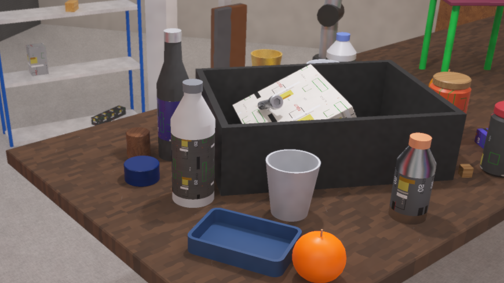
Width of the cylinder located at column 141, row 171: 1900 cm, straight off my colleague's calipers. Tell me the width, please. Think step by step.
1900 cm can't be right, so I'll go by the picture.
Depth ≈ 105.7 cm
Endpoints: (124, 171), (159, 171)
Size in the image = 159 − 124 = 35 px
Focal length ≈ 630 px
True size = depth × size in the image / focal length = 105.7 × 35 / 630 = 5.9 cm
